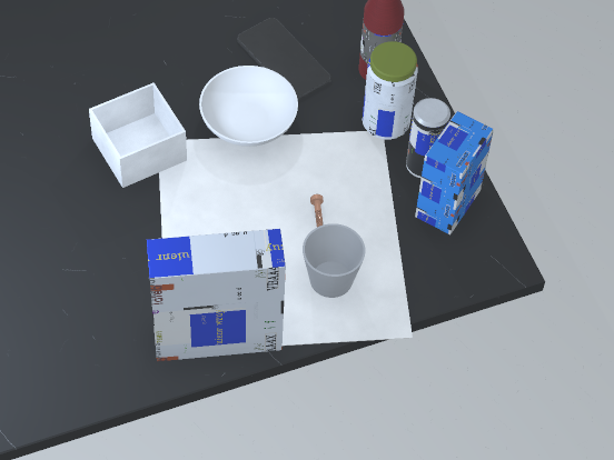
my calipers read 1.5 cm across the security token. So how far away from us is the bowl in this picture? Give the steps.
Physical span ≈ 14.7 cm
Edges: (199, 106), (297, 106)
Apparent span = 297 - 199 = 98 px
Focal length ≈ 1620 px
Depth = focal length * physical span / apparent span = 1620 * 14.7 / 98 = 243.0 cm
